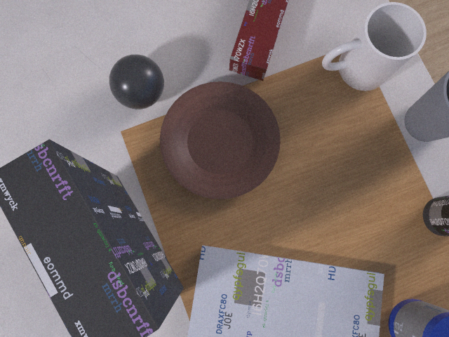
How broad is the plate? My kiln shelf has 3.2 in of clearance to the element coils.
5.9 in
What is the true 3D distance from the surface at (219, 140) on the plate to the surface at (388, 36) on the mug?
9.9 in
